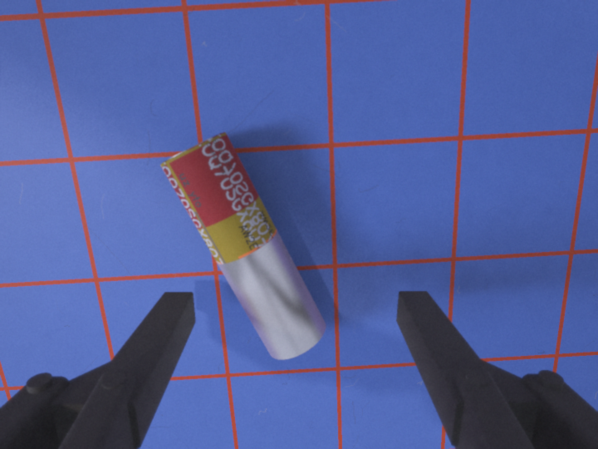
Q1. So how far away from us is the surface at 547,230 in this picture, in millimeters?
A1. 138 mm

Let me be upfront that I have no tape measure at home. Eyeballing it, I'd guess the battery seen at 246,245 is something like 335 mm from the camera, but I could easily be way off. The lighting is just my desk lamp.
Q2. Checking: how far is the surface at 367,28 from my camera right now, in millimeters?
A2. 120 mm

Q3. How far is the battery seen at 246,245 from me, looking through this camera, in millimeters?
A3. 116 mm

